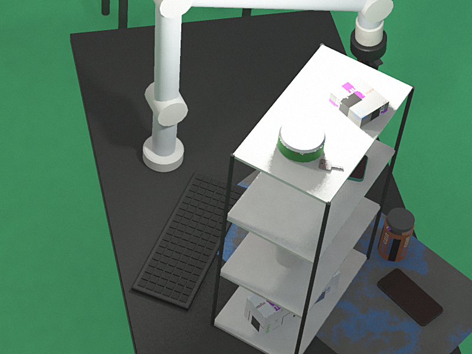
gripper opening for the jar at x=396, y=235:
0.2 feet
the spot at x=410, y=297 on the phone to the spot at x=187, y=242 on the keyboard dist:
1.6 feet
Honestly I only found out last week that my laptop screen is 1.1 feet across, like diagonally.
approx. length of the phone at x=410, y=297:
0.5 feet
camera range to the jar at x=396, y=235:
9.4 feet
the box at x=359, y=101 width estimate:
0.3 feet
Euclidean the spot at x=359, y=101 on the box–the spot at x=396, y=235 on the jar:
1.6 feet
